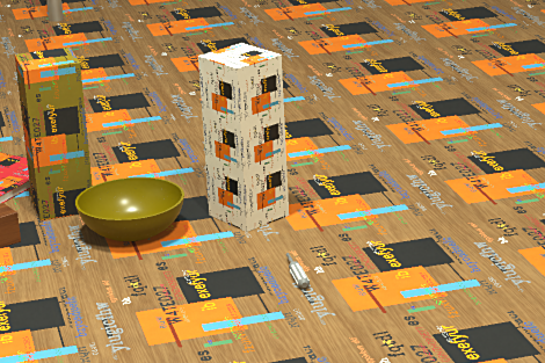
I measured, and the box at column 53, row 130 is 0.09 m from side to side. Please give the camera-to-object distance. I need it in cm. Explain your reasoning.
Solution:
Actual span ≈ 9.0 cm (given)
Endpoints: (25, 137), (86, 130)
Span in the image = √((86 - 25)² + (137 - 130)²) = 61 px
Focal length ≈ 1440 px
Depth = focal length · actual span / span in the image = 1440 · 9.0 / 61 = 212.5 cm
